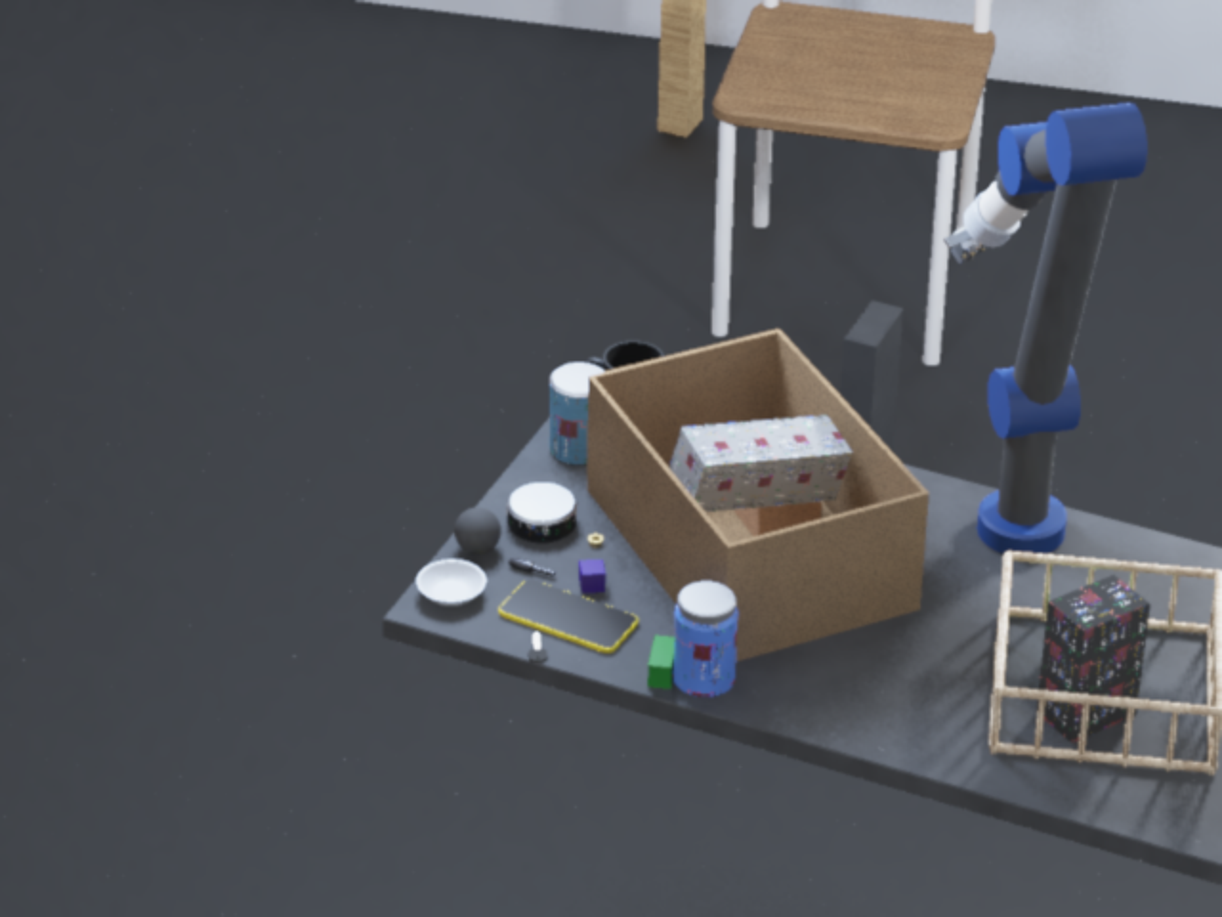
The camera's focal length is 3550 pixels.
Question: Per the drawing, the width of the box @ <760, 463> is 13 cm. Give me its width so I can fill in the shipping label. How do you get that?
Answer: Real span = 13.0 cm (as stated)
No estimate is needed, so the answer is 13.0 cm.
